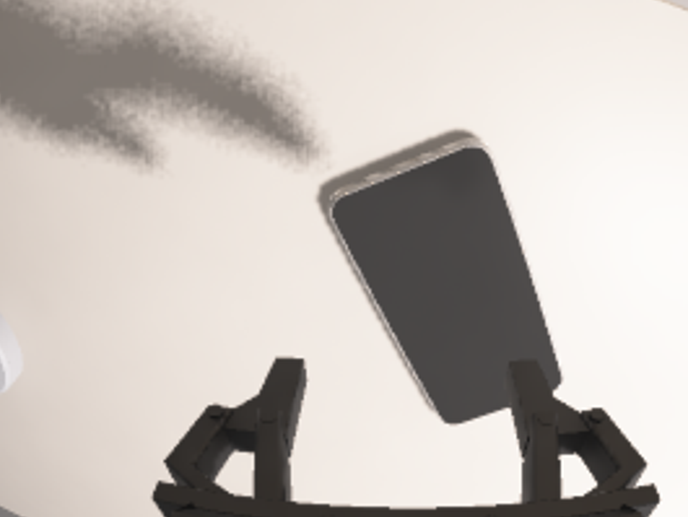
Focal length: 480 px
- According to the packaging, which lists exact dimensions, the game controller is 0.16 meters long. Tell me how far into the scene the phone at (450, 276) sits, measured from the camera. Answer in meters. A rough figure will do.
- approx. 0.22 meters
